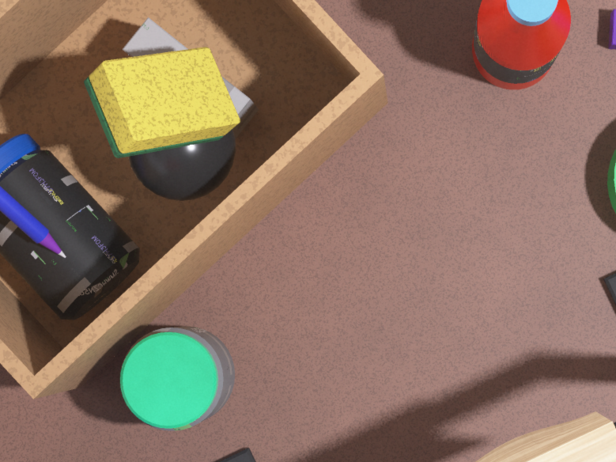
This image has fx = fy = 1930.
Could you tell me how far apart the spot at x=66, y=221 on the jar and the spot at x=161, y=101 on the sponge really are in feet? 0.5 feet
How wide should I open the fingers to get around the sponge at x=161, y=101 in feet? 0.2 feet
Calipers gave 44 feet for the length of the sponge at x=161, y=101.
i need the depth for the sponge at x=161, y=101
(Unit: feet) 3.9 feet
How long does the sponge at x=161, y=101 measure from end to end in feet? I think there's been a mix-up: it looks like 0.3 feet, not 44 feet.
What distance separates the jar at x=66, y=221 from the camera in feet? 4.3 feet
